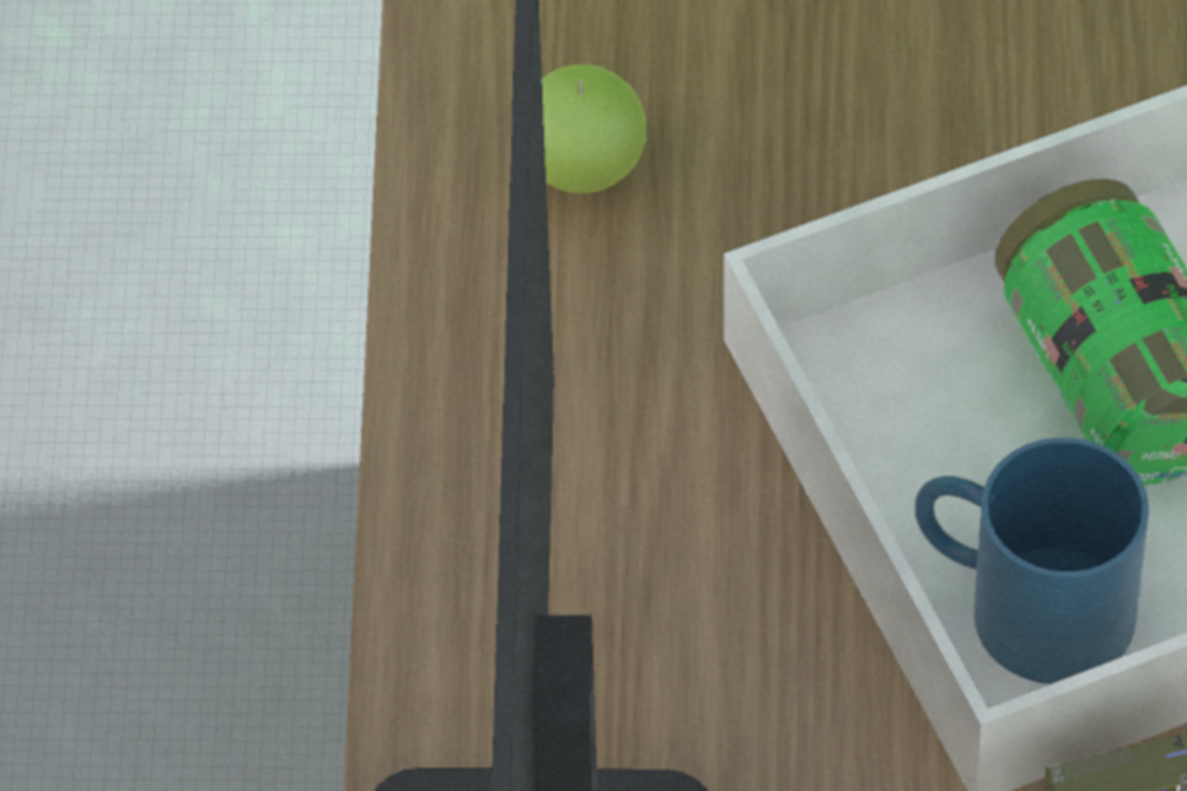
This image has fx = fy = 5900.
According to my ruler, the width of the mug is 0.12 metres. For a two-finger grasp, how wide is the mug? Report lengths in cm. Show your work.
Actual size = 12.0 cm (from the question)
There's nothing to calculate: the width is 12.0 cm.
